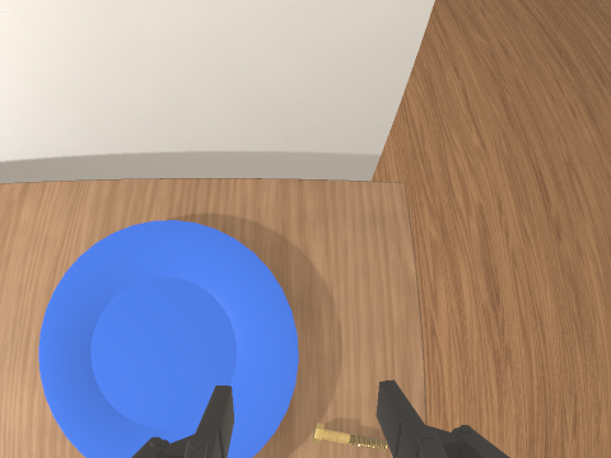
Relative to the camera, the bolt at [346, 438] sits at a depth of 9 inches.
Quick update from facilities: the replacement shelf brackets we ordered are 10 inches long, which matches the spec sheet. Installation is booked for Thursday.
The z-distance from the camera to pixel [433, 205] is 44 inches.
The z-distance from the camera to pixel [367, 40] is 12 inches.
